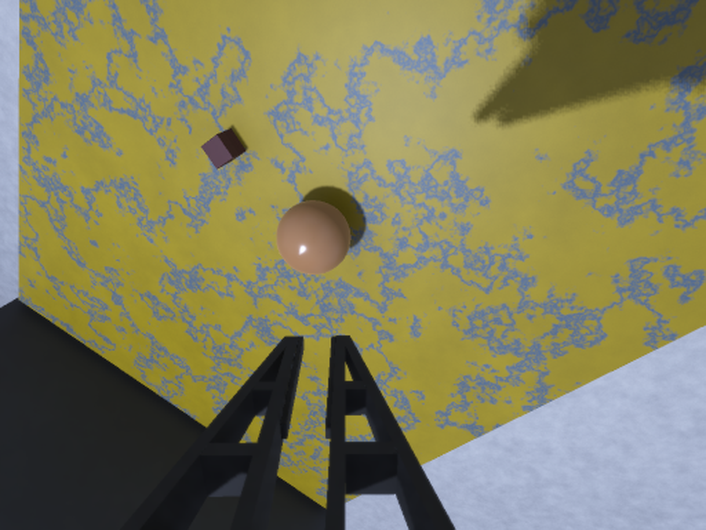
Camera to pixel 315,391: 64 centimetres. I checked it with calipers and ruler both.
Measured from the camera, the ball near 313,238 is 38.6 centimetres away.
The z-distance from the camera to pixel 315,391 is 64 centimetres.
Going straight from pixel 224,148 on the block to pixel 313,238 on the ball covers 14.6 centimetres.
